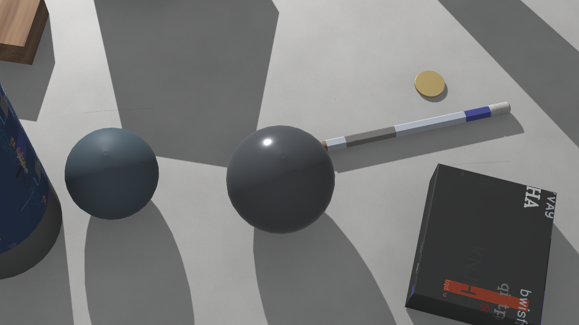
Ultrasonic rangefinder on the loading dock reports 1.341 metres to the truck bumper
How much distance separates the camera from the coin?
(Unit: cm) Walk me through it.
Physical span ≈ 2.1 cm
Endpoints: (414, 84), (444, 84)
Apparent span = 444 - 414 = 30 px
Focal length ≈ 840 px
Depth = focal length · physical span / apparent span = 840 · 2.1 / 30 = 58.8 cm
